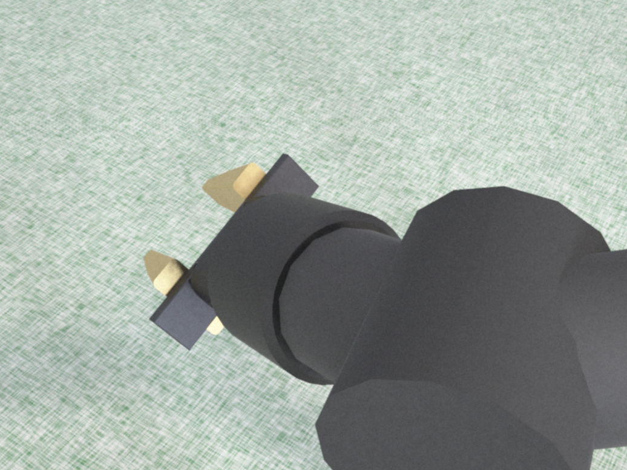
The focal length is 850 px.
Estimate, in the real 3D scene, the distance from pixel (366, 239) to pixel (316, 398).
53.2 cm
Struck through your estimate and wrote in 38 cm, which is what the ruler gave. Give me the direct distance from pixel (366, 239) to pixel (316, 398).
38 cm
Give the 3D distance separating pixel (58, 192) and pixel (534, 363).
60.8 cm
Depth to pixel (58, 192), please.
69.6 cm
